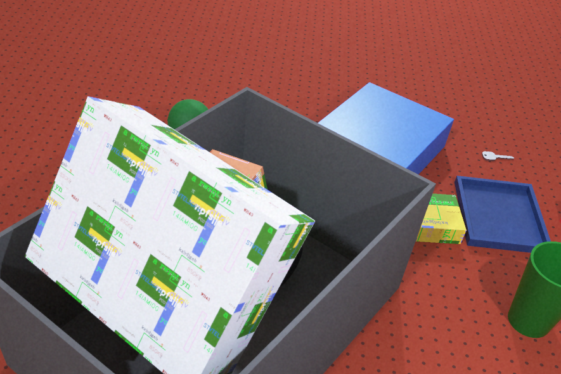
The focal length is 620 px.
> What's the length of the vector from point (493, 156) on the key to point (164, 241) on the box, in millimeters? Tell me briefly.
Straight line: 676 mm.
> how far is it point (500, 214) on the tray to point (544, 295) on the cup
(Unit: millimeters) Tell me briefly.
Close to 230 mm.
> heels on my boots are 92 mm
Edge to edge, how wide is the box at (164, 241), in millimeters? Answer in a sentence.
It's about 209 mm across.
